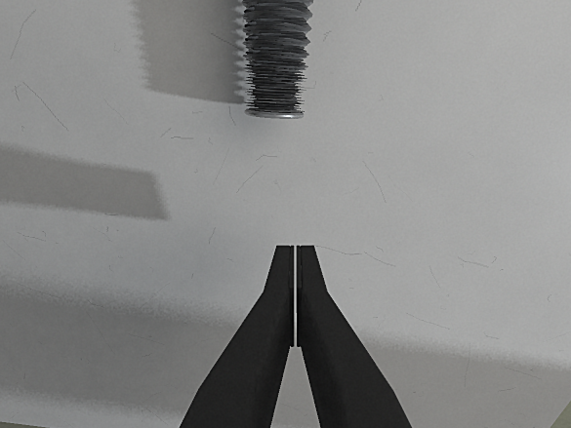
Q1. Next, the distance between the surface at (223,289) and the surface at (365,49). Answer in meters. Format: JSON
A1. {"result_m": 0.128}

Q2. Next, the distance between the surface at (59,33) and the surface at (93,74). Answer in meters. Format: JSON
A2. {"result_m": 0.016}

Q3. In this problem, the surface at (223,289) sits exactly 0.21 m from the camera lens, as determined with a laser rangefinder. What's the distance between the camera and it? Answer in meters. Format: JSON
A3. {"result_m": 0.21}

